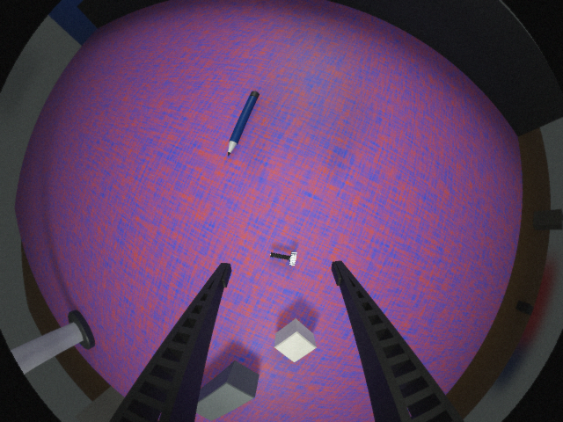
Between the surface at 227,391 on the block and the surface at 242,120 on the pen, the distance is 30 centimetres.
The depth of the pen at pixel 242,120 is 19 centimetres.
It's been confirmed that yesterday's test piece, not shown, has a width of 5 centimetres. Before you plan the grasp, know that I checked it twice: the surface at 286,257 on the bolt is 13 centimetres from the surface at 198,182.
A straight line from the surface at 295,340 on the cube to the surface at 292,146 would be 21 centimetres long.
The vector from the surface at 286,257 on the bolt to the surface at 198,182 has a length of 13 centimetres.
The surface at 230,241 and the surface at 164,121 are 19 centimetres apart.
